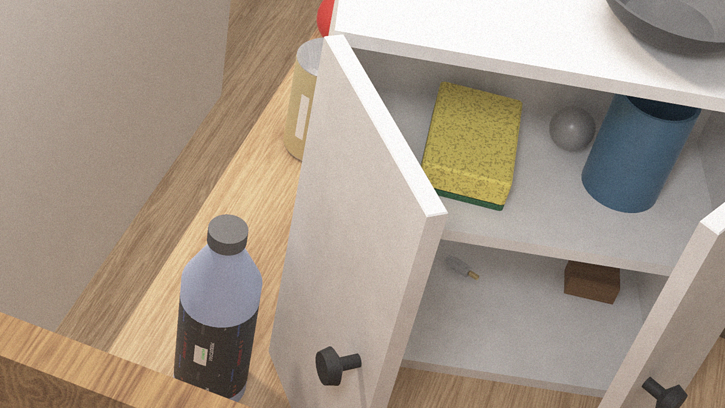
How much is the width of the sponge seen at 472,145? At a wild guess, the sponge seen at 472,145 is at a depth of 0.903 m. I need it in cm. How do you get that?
Depth ≈ 90.7 cm
Edge pixels: (428, 135), (514, 156)
Span in the image = √((514 − 428)² + (156 − 135)²) = 89 px
Focal length ≈ 1110 px
True span = depth × span in the image ÷ focal length = 90.7 × 89 ÷ 1110 = 7.3 cm
